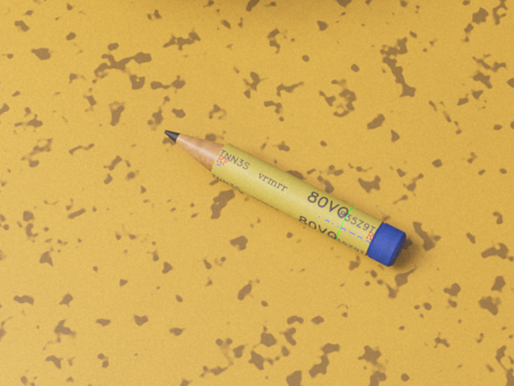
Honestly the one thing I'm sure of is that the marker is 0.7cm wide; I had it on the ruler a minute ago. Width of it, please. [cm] 0.7cm.
